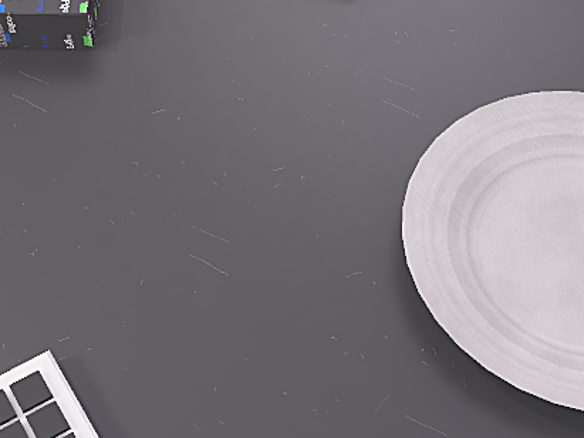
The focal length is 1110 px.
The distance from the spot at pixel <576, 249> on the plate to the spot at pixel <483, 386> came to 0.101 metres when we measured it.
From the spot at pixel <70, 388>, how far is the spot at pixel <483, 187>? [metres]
It comes to 0.258 metres.
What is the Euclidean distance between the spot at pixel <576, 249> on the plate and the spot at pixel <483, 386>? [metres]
From what you told me, 0.101 metres.
